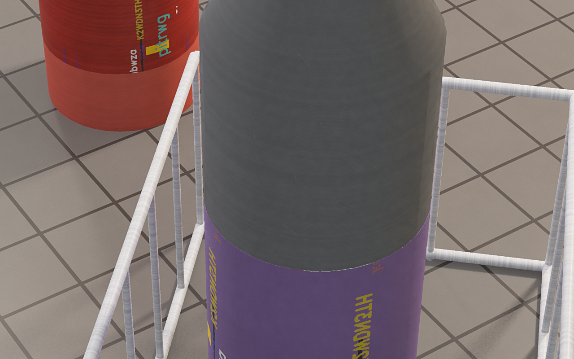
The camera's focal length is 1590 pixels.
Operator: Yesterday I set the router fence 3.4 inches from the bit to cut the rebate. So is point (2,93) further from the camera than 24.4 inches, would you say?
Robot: yes
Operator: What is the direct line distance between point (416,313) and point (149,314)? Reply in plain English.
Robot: Straight-line distance, point (416,313) to point (149,314): 7.5 inches.
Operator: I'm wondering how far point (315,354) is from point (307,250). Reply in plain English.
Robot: In the real scene, point (307,250) and point (315,354) are separated by 2.1 inches, point to point.
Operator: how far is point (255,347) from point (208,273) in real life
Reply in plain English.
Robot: The direct distance between point (208,273) and point (255,347) works out to 1.4 inches.
